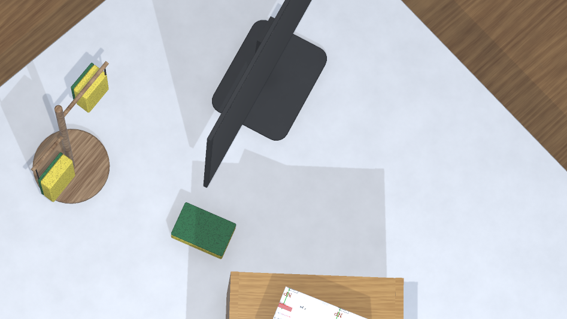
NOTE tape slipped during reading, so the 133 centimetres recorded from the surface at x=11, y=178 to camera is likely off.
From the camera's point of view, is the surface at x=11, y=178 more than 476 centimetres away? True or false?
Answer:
False
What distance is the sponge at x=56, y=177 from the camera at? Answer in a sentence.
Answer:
I'd estimate 317 centimetres.
